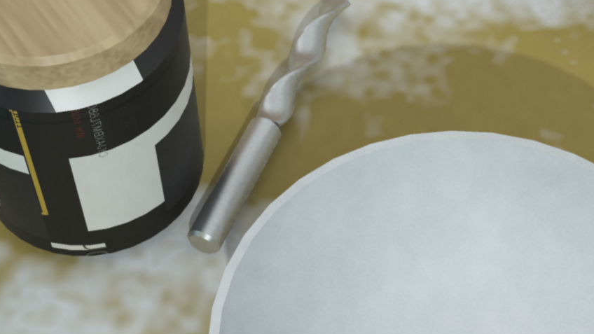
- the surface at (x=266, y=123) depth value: 49 cm
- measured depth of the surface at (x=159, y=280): 47 cm
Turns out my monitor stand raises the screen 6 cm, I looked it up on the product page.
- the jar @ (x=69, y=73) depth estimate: 39 cm
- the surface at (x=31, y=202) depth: 44 cm
